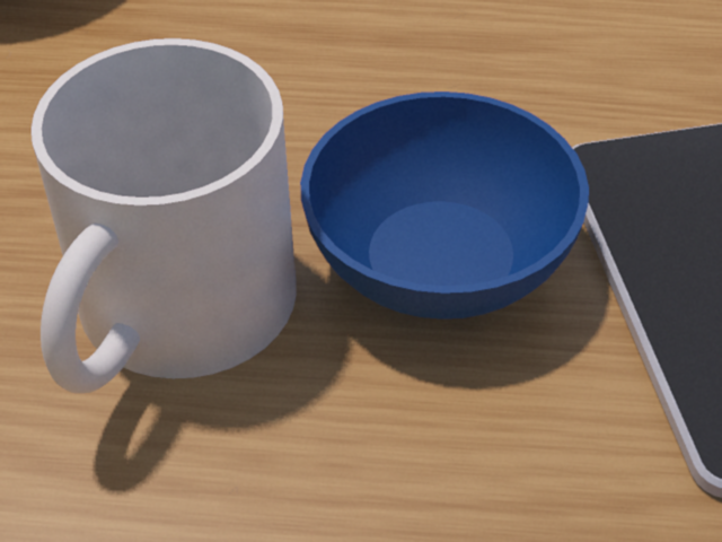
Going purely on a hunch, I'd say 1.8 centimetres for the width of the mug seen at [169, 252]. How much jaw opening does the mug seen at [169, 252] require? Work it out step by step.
Depth ≈ 41.6 cm
Edges: (54, 221), (289, 203)
Apparent span = √((289 - 54)² + (221 - 203)²) = 236 px
Focal length ≈ 1320 px
Real span = depth · apparent span / focal length = 41.6 · 236 / 1320 = 7.4 cm
